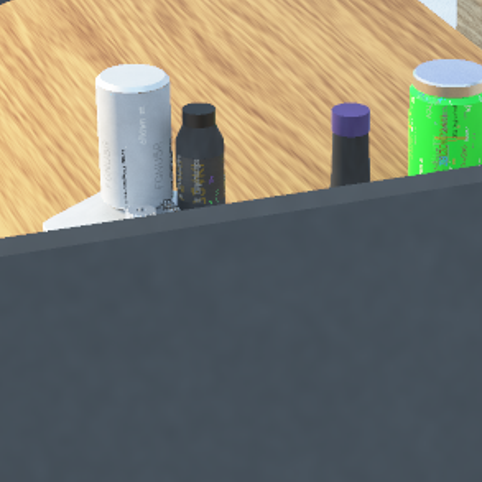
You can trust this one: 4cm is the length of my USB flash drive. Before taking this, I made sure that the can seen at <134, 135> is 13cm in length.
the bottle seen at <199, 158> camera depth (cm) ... 220
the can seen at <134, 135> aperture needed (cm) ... 7
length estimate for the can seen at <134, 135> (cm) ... 13
